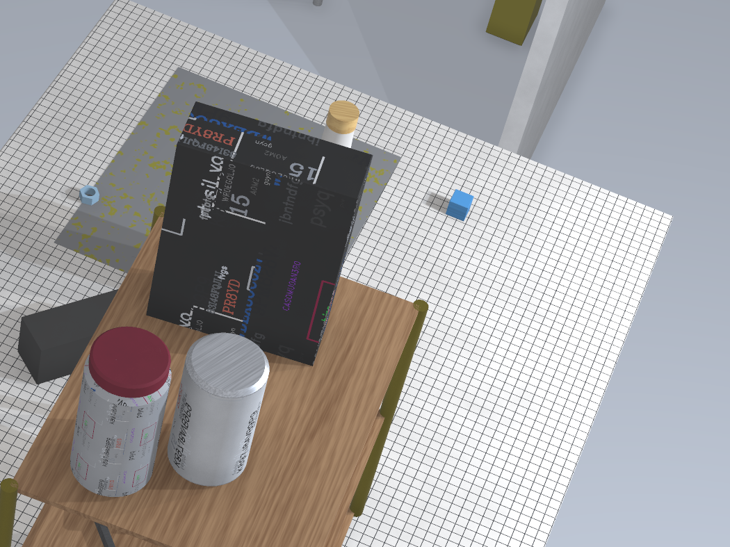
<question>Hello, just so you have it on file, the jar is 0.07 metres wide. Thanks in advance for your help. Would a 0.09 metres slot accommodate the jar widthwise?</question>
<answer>yes</answer>
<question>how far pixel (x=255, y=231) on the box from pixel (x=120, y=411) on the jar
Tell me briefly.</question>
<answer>It comes to 0.22 metres.</answer>
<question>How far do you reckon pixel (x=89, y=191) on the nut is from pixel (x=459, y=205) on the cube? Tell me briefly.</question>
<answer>0.45 metres</answer>
